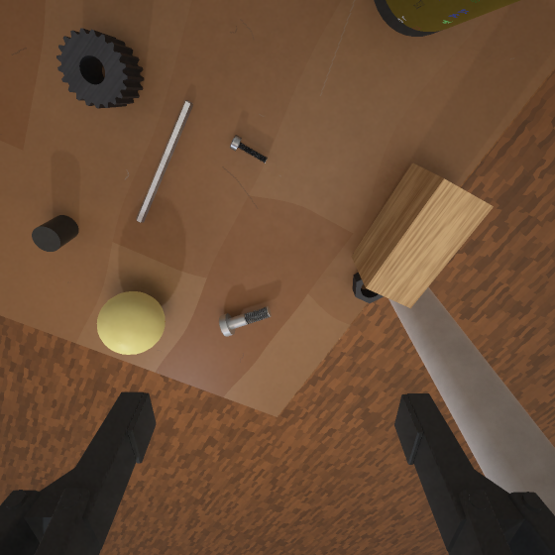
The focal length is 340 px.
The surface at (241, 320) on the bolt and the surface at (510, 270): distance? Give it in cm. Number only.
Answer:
119.6
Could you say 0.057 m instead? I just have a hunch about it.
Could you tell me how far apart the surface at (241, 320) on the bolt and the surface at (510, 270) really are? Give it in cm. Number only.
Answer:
119.6
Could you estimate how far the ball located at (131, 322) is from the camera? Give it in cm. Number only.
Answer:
19.6
